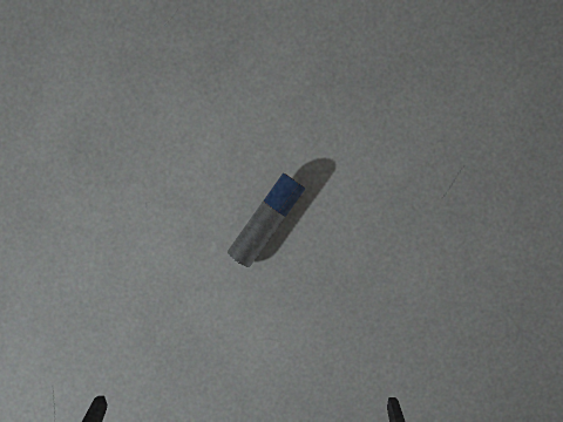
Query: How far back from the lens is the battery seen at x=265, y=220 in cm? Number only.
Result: 20.6
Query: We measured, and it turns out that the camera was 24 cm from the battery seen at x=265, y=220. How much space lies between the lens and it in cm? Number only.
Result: 24
